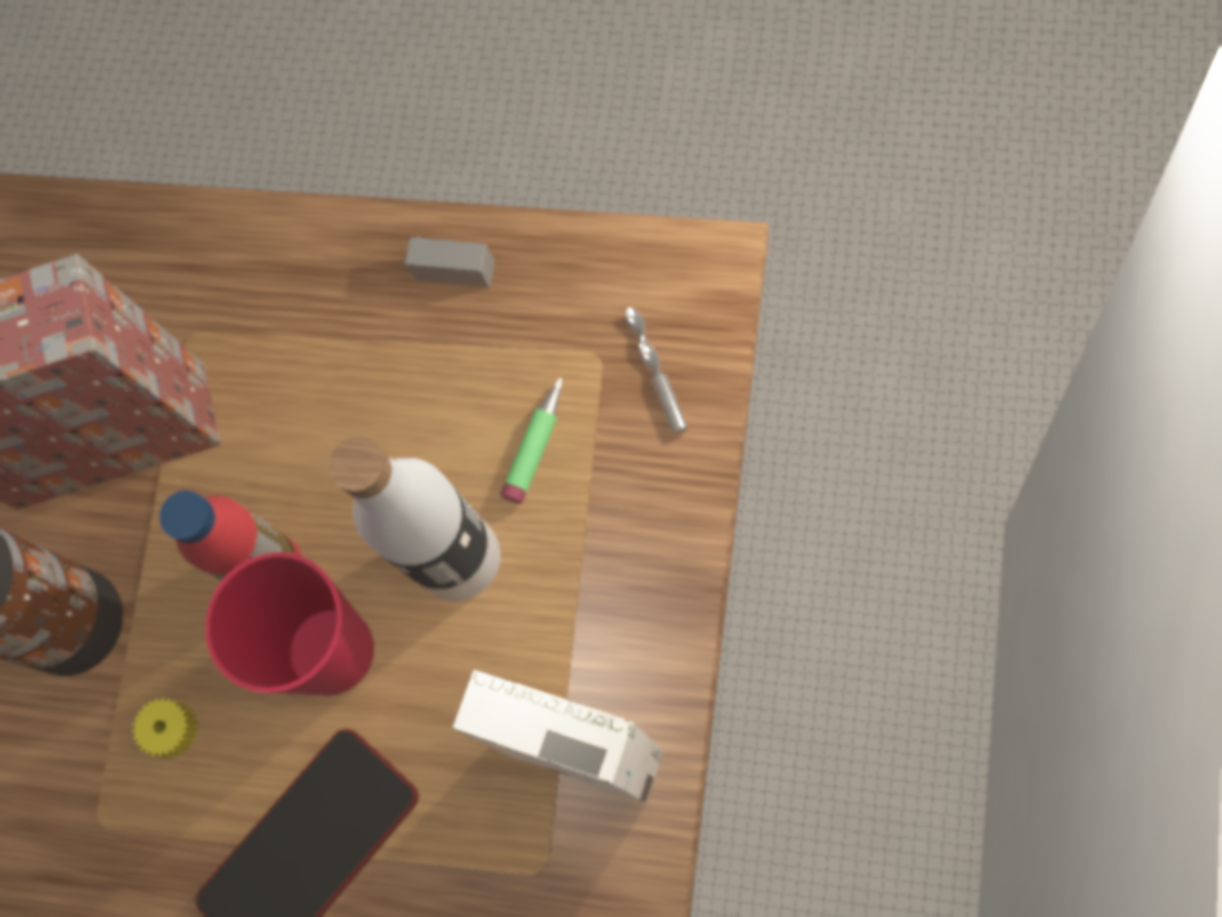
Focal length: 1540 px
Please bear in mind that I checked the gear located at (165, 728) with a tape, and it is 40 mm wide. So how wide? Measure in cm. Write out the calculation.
Physical span = 4.0 cm (from the question)
No estimate is needed, so the answer is 4.0 cm.
